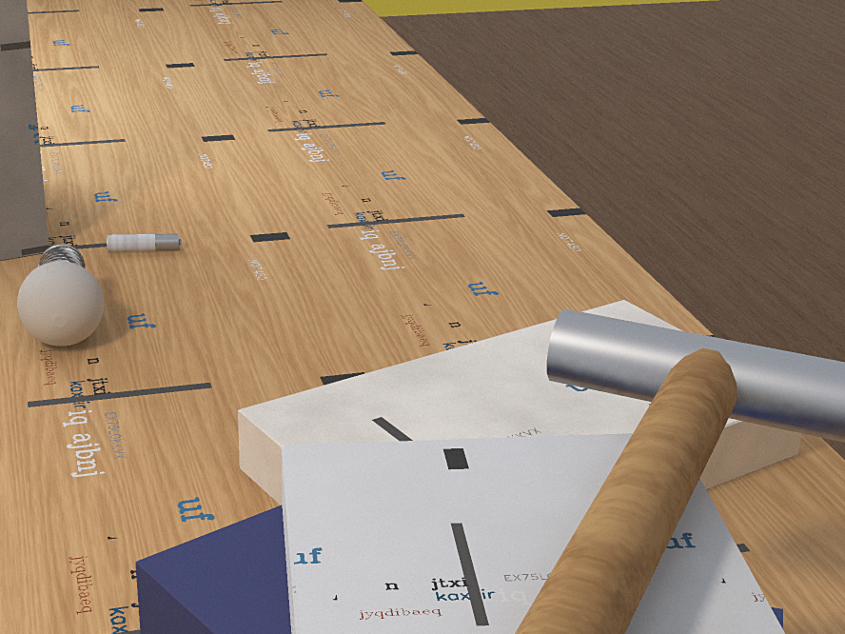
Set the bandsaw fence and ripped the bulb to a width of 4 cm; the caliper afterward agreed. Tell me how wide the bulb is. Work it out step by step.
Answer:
Real size ≈ 4.0 cm (from the question)
Answer: 4.0 cm
